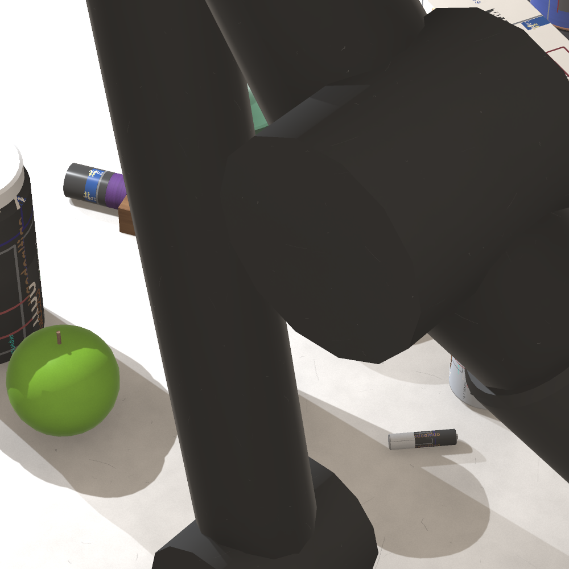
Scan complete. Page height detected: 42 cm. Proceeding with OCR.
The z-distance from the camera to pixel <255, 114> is 163.2 cm.
